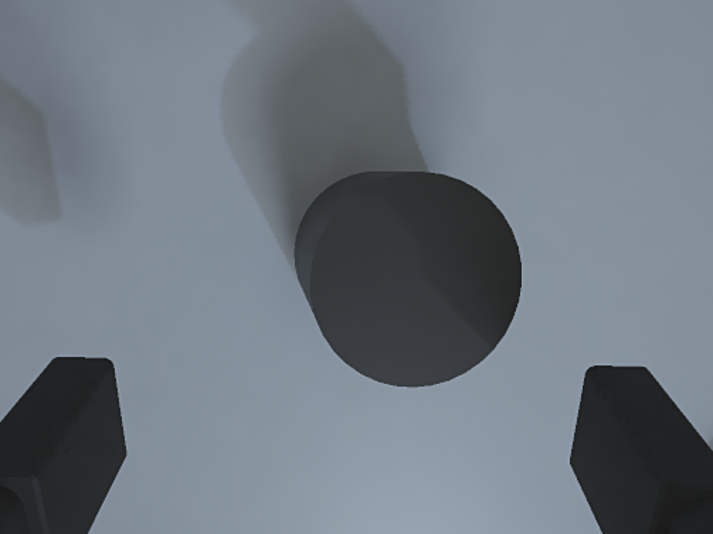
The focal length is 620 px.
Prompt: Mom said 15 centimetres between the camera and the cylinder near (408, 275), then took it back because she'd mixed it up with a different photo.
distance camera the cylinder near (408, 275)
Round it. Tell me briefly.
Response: Roughly 12 centimetres.

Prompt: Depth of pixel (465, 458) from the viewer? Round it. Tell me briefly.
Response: Maybe 17 centimetres.

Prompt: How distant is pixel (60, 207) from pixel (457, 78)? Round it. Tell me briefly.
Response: roughly 10 centimetres

